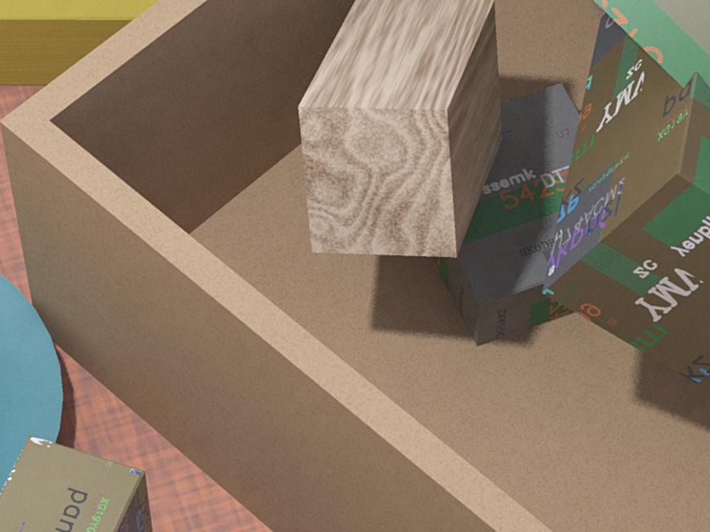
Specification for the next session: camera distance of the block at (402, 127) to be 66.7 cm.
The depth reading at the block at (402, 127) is 89.6 cm.
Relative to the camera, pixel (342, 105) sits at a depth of 89.9 cm.
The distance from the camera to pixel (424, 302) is 99.1 cm.
